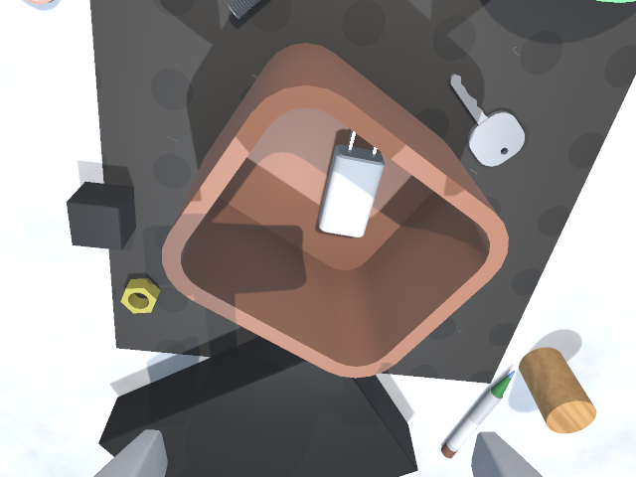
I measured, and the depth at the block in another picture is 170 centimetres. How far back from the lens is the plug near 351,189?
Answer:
25.6 centimetres
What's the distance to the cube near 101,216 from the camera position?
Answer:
25.5 centimetres
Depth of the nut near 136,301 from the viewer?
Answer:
31.1 centimetres
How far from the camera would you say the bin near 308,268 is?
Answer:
28.3 centimetres
